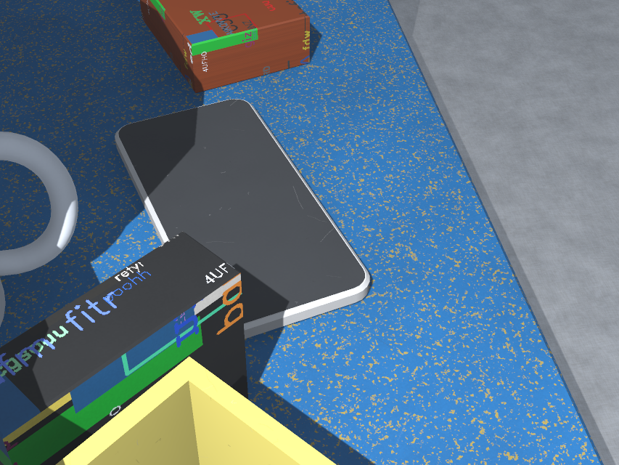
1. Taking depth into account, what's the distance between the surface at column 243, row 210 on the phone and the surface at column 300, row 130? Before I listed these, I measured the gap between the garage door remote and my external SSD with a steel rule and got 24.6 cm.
7.5 cm
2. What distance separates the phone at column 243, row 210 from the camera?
39.6 cm
